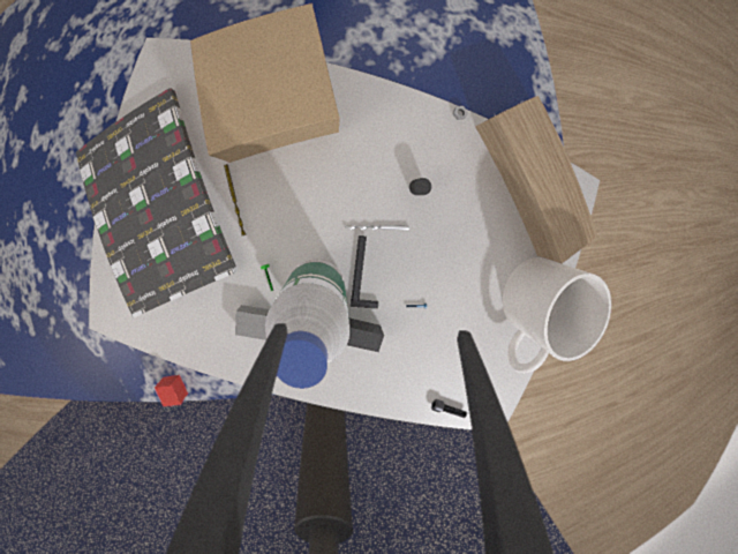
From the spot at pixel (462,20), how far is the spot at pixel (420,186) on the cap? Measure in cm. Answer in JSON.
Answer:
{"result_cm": 20.7}
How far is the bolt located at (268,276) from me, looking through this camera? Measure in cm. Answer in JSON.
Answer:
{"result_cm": 31.6}
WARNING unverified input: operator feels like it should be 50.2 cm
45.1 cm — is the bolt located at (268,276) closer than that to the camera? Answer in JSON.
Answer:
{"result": true}
